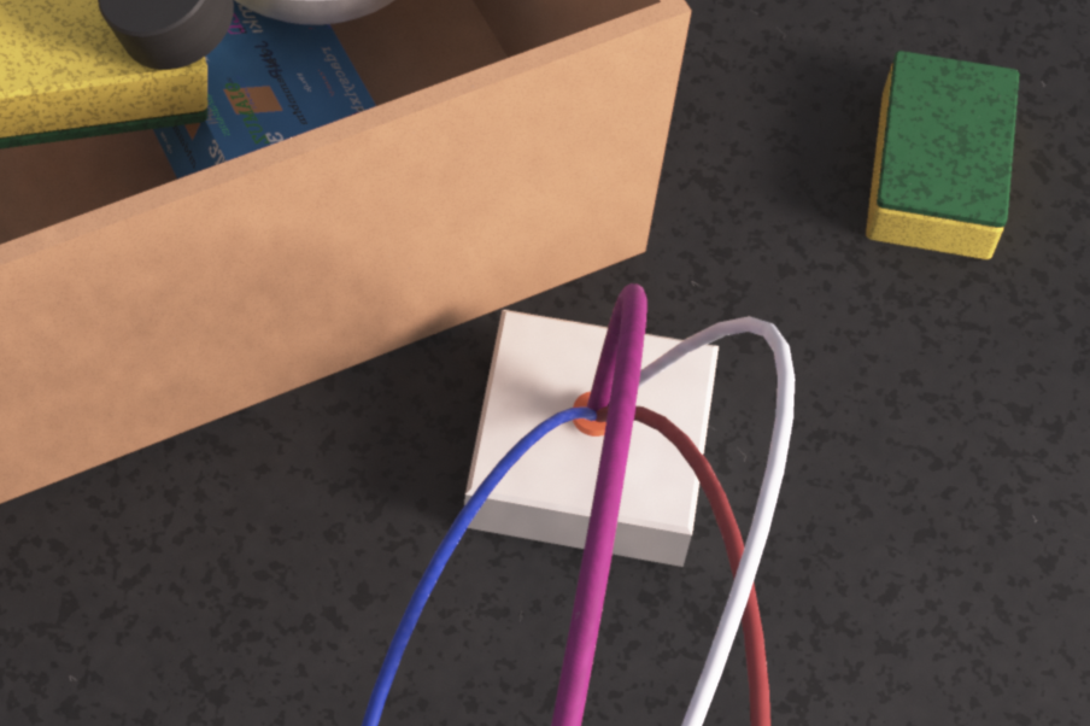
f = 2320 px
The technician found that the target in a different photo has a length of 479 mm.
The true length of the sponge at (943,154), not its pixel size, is 91 mm.
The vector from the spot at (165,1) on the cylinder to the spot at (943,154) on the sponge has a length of 355 mm.
